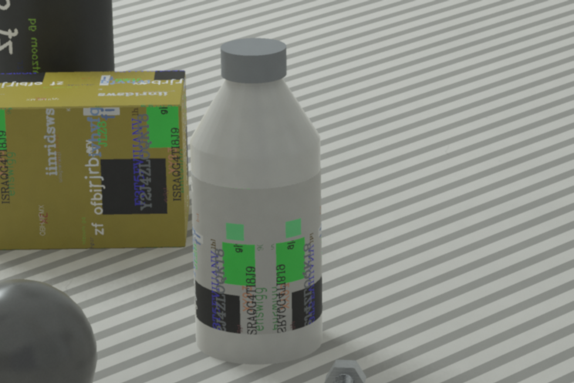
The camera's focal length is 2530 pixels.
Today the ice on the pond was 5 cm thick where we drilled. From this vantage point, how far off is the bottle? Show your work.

Real span ≈ 5.9 cm
Opposite edges: (192, 202), (320, 199)
Span in the image = sqrt((320 - 192)^2 + (202 - 199)^2) = 128 px
Distance from the camera = focal length * real span / span in the image = 2530 * 5.9 / 128 = 116.6 cm
